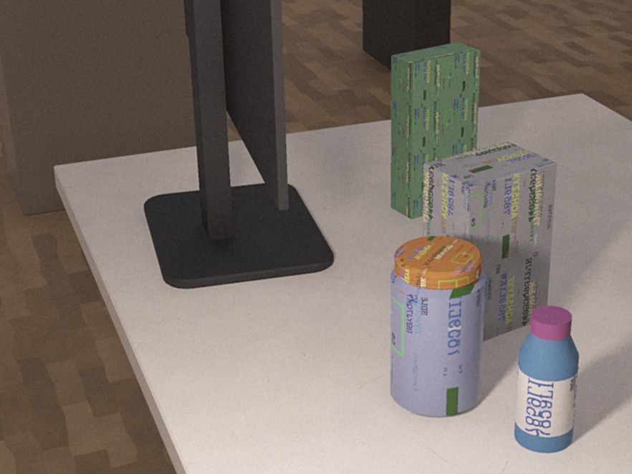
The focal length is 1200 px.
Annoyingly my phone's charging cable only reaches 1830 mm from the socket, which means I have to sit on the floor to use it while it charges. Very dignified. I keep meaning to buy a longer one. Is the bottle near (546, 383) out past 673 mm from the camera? Yep
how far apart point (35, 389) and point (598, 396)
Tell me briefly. The Euclidean distance from point (35, 389) to point (598, 396) measures 1426 mm.
